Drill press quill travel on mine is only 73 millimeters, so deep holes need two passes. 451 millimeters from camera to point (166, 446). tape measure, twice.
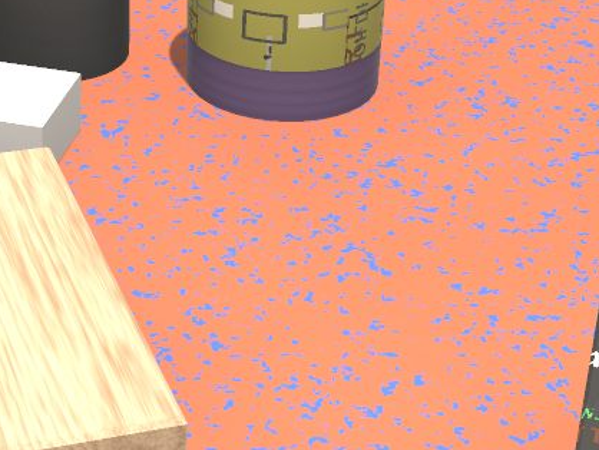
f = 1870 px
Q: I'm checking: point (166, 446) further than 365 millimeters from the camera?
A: yes
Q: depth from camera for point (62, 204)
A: about 530 millimeters
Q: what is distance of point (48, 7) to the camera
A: about 674 millimeters
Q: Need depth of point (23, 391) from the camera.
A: about 454 millimeters
